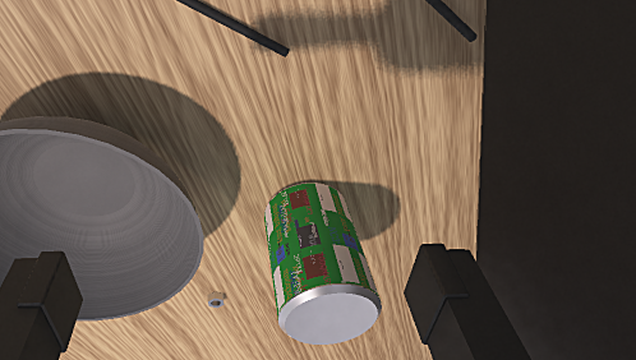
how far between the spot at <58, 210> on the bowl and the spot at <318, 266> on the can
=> Approx. 22.2 cm
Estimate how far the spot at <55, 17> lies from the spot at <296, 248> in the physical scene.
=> Approx. 22.4 cm
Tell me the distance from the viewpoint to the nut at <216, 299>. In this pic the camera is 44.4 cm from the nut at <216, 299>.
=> 44.4 cm
